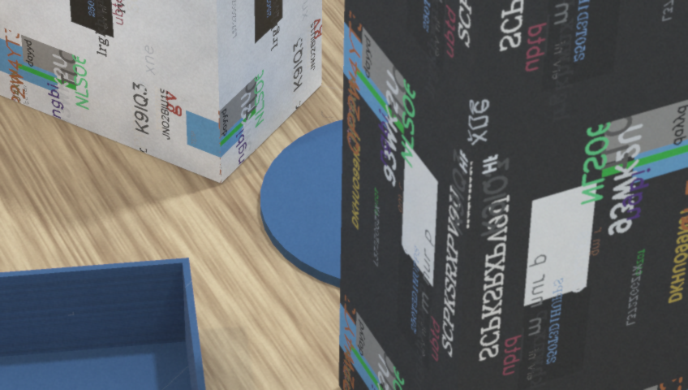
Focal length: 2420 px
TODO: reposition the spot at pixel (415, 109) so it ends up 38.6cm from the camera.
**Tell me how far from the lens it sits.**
Approx. 62.1cm

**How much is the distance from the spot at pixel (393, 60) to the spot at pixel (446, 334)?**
Approx. 7.5cm

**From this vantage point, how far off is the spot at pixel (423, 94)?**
Approx. 61.3cm

